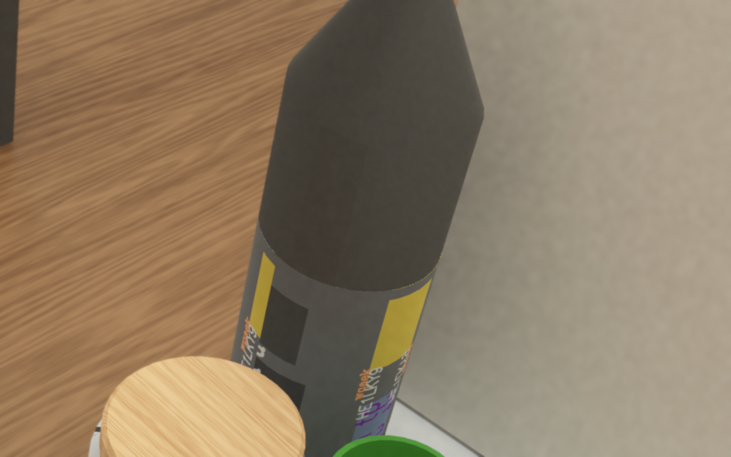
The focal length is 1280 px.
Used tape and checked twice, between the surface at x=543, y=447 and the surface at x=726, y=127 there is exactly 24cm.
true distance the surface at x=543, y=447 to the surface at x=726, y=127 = 24cm
